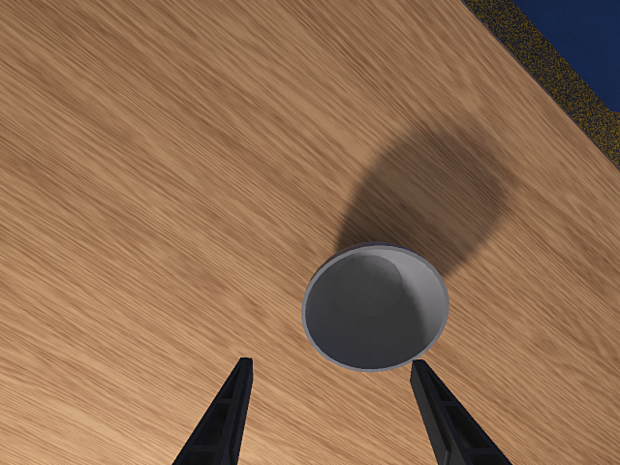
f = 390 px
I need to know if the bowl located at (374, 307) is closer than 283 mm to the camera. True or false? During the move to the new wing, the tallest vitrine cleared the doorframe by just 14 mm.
false
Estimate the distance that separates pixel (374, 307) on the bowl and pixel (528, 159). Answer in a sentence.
I get 168 mm.
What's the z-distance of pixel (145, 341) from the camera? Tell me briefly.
Maybe 358 mm.
